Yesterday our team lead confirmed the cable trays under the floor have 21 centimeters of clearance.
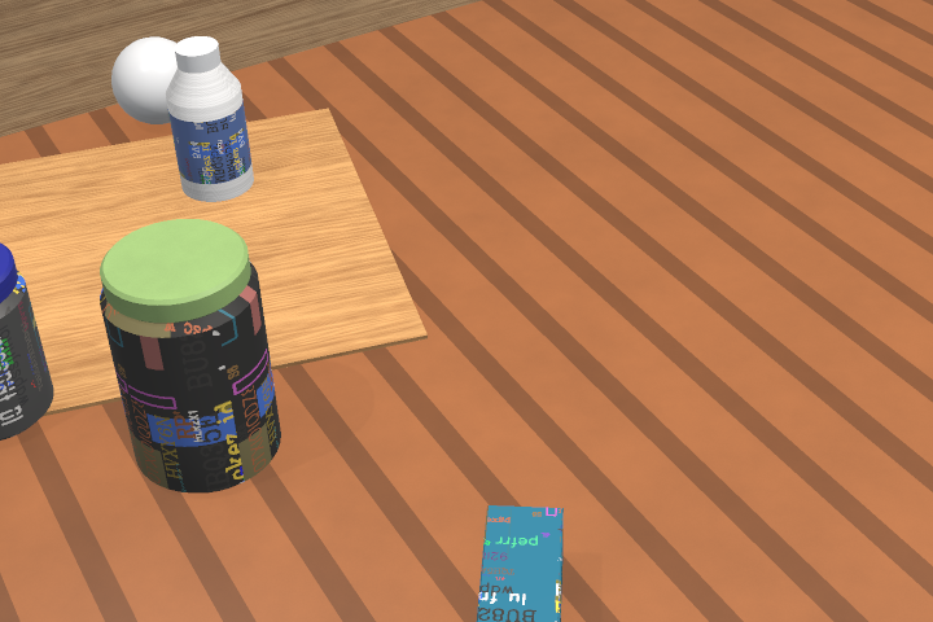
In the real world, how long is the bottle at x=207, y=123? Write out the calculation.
Distance ≈ 101.7 cm
Opposite edges: (194, 36), (221, 200)
Apparent size = √((221 - 194)² + (200 - 36)²) = 166 px
Focal length ≈ 1450 px
True size = distance · apparent size / focal length = 101.7 · 166 / 1450 = 11.6 cm
